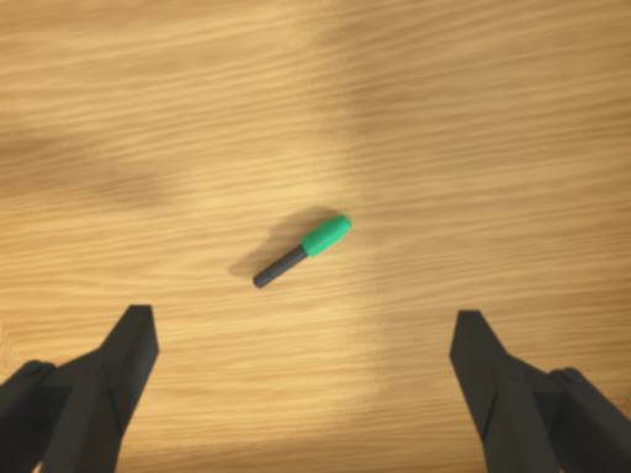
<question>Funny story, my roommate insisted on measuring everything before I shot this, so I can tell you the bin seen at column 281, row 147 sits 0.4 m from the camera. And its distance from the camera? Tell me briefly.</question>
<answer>I'll go with the given 0.4 m.</answer>
